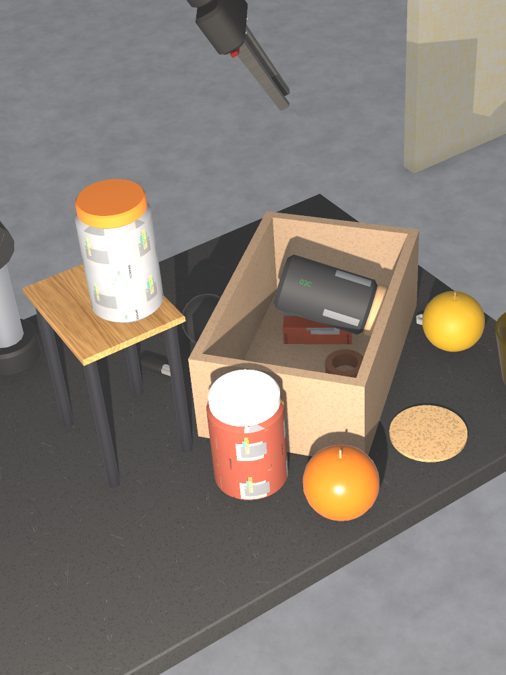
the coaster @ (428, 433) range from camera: 4 feet
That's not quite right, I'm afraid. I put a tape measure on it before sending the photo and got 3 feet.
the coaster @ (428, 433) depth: 3 feet
